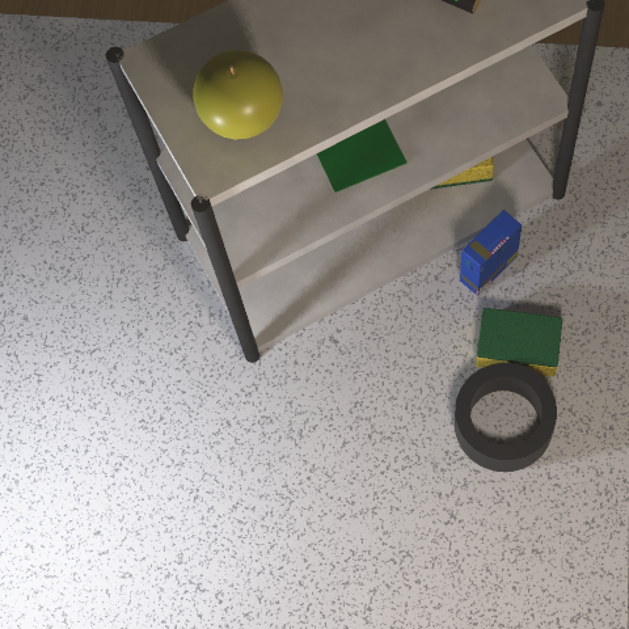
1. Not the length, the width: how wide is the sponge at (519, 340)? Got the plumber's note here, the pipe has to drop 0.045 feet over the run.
roughly 0.2 feet
